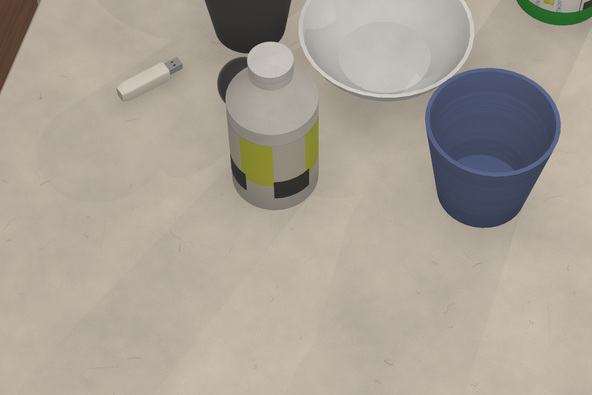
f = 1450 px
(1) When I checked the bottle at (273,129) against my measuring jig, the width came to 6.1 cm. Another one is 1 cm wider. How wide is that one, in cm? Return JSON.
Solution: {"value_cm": 7.1}
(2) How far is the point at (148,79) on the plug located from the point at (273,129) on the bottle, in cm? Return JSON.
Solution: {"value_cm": 16.6}
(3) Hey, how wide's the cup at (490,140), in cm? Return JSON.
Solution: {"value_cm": 8.6}
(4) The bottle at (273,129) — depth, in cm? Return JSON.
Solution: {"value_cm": 95.3}
